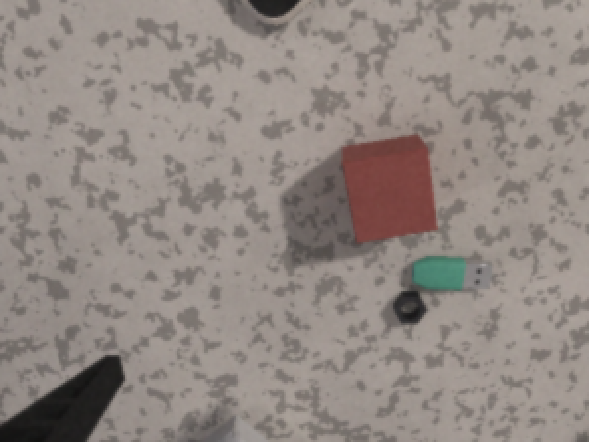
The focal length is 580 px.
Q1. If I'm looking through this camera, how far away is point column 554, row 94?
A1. 0.219 metres

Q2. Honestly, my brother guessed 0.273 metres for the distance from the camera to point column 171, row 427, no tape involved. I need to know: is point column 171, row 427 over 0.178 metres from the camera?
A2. yes

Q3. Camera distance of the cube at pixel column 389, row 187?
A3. 0.205 metres

